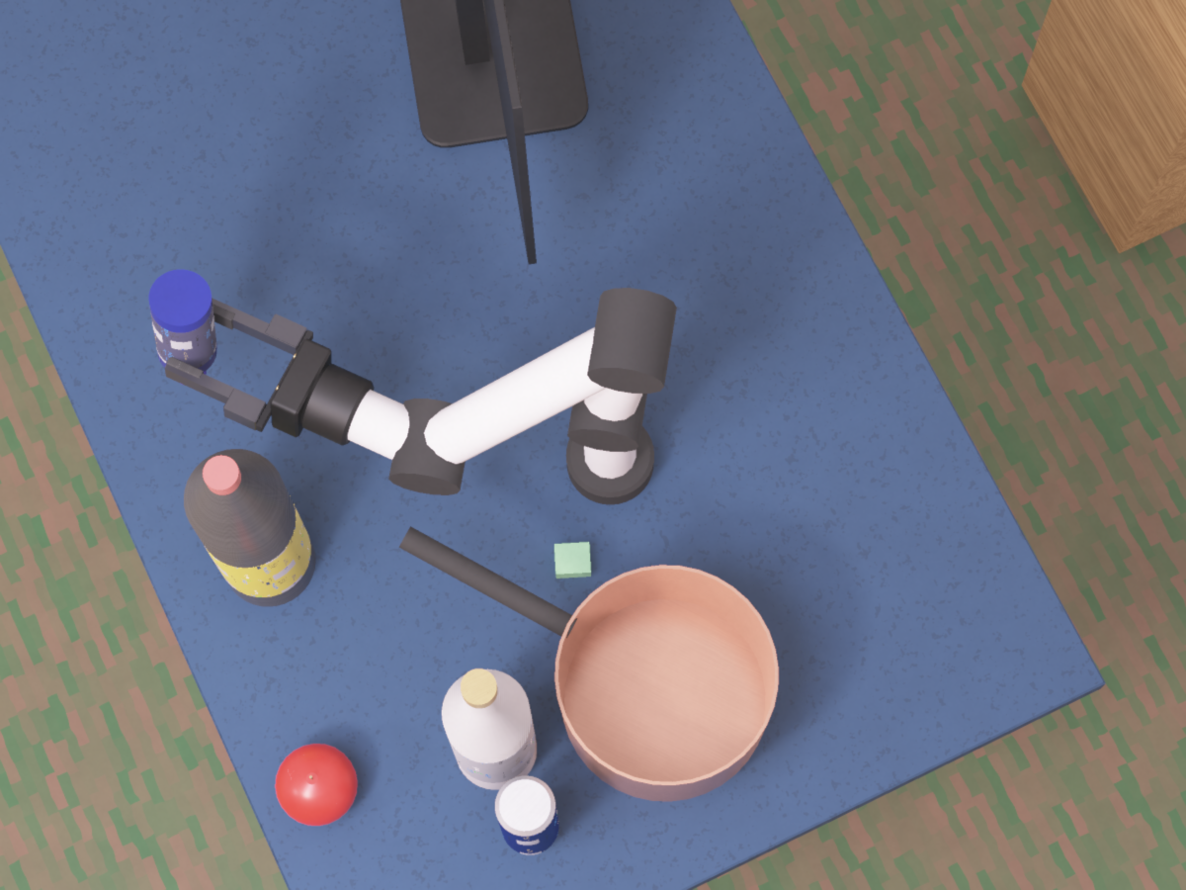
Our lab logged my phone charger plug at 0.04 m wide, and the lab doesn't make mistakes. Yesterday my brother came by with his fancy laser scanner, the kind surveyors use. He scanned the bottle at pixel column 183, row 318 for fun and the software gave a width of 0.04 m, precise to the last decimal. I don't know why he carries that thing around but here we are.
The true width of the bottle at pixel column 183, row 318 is 0.04 m.
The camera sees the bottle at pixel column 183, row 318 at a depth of 1.72 m.
